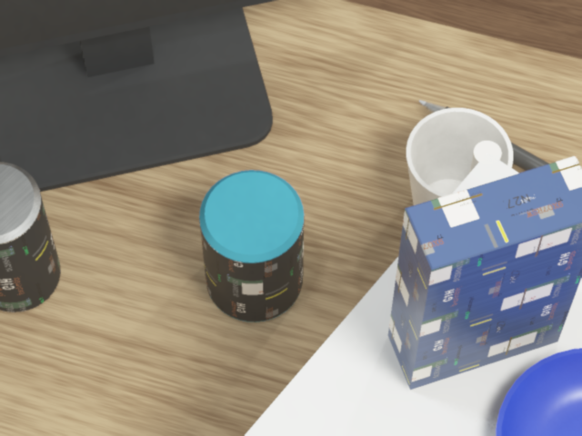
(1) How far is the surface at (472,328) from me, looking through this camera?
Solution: 91.2 cm.
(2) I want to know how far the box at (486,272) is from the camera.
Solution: 84.9 cm.
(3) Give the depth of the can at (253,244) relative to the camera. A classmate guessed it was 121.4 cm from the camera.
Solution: 113.4 cm.
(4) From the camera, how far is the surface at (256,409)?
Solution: 119.5 cm.
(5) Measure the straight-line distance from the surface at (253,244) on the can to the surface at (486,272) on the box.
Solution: 31.3 cm.
